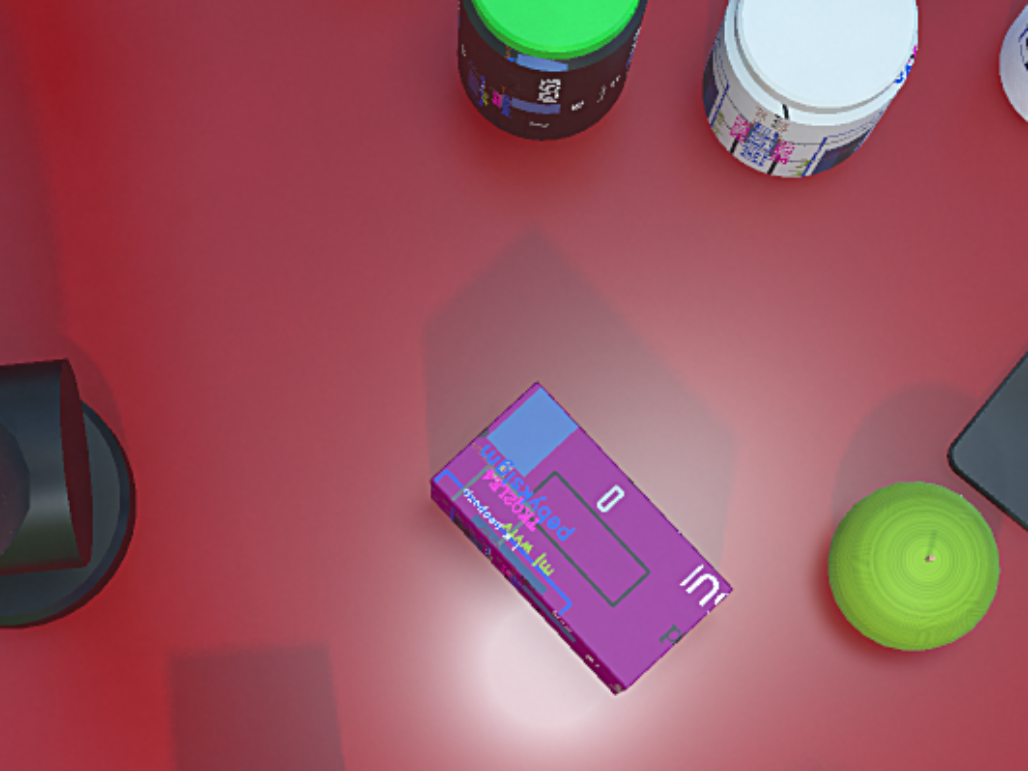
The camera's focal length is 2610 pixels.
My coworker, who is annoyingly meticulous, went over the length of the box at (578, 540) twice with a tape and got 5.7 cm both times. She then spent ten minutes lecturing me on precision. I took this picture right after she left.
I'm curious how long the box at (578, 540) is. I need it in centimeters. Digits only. 5.7
